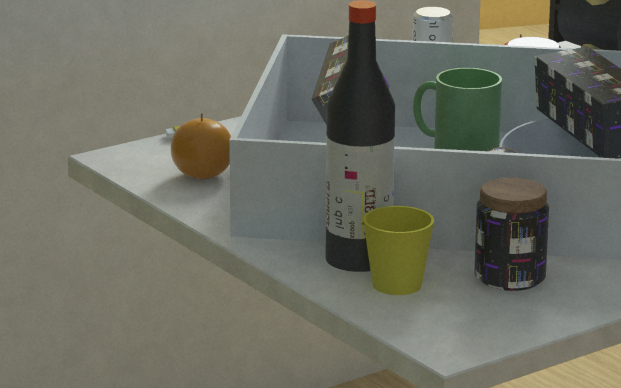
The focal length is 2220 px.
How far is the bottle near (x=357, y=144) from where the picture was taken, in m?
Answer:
2.43
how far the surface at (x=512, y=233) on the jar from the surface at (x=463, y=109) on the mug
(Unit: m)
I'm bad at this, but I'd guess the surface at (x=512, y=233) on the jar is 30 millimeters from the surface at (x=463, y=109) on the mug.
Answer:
0.36
